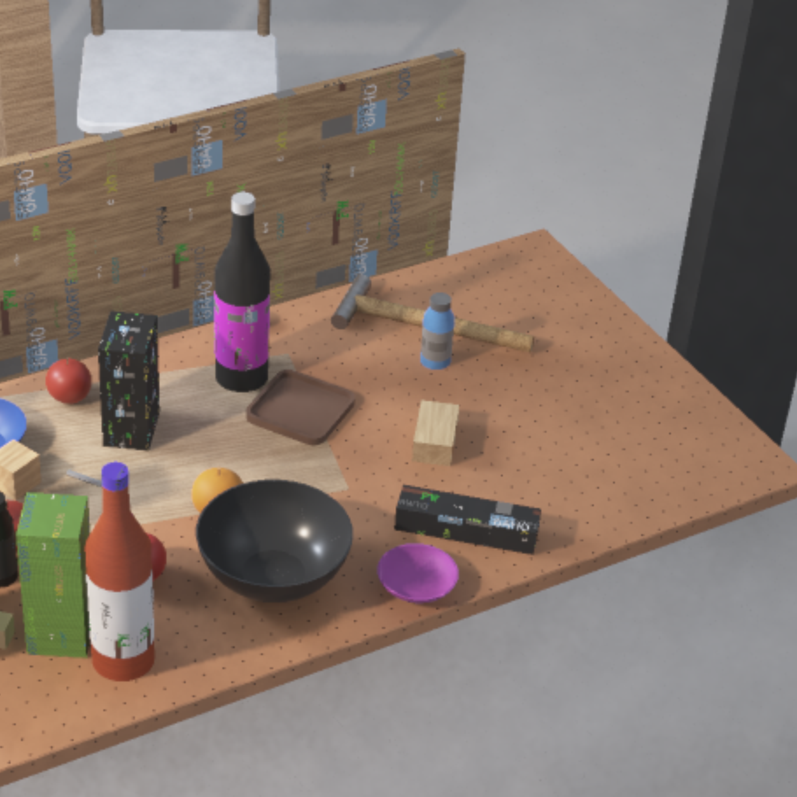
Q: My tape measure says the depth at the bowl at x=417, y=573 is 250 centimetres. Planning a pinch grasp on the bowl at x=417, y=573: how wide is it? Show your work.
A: Distance = 250.0 cm (as stated)
Edges: (377, 572), (458, 572)
Apparent size = 458 − 377 = 81 px
Focal length ≈ 1960 px
Physical size = distance × apparent size / focal length = 250.0 × 81 / 1960 = 10.3 cm
